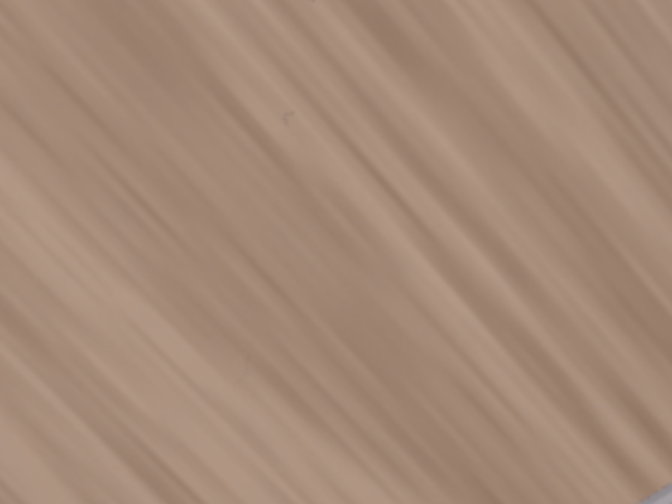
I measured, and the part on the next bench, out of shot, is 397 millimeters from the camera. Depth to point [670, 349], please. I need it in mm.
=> about 444 millimeters
